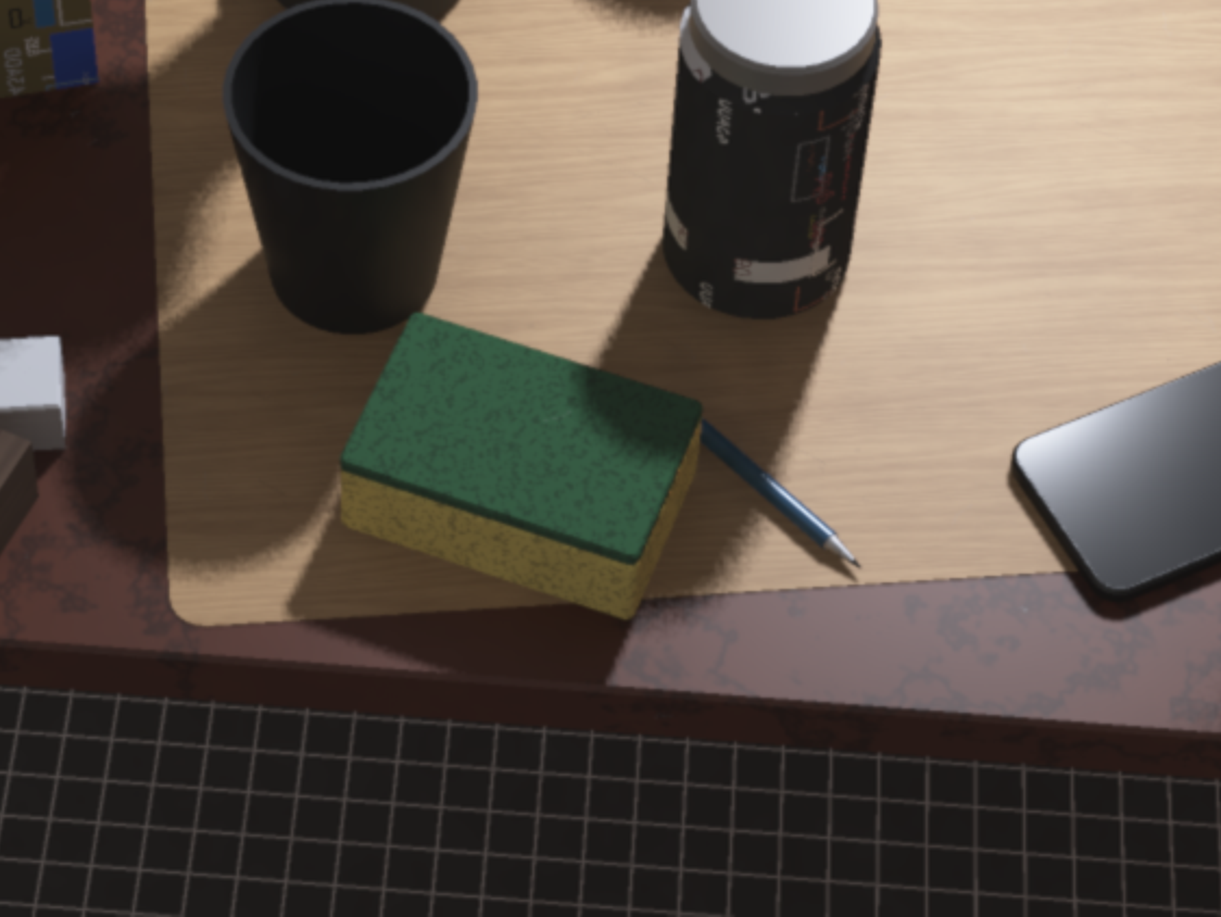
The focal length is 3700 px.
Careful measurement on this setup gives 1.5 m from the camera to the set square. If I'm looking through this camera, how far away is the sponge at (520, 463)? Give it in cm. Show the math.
Real size ≈ 11.5 cm
Edges: (364, 410), (675, 514)
Size in the image = sqrt((675 - 364)^2 + (514 - 410)^2) = 328 px
Distance = focal length * real size / size in the image = 3700 * 11.5 / 328 = 129.7 cm
